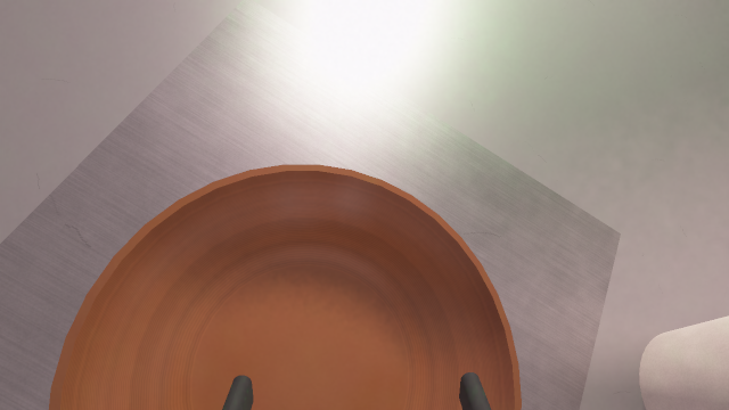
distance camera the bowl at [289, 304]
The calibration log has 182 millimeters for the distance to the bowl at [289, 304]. 182 millimeters
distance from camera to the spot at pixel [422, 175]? ~227 millimeters
